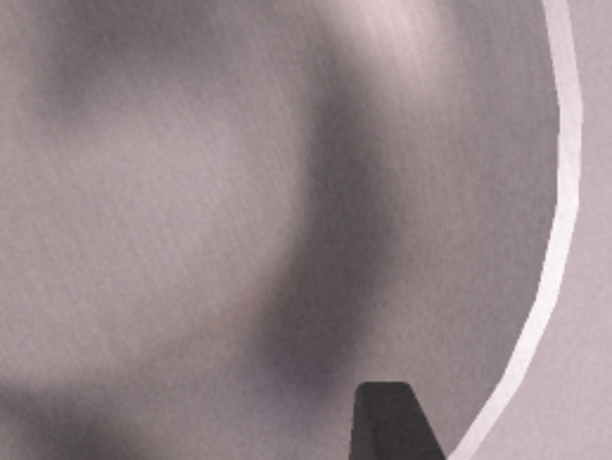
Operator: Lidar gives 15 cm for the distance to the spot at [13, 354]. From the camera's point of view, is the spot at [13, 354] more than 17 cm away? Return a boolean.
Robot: False
